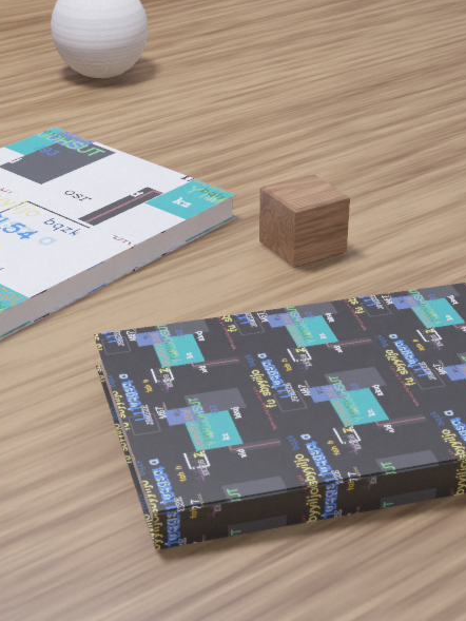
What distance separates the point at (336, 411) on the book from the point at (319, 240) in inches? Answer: about 6.2 inches
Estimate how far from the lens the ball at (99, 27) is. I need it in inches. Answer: about 31.5 inches
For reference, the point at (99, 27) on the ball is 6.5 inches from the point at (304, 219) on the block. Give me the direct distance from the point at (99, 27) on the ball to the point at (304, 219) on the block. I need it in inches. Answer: 6.5 inches
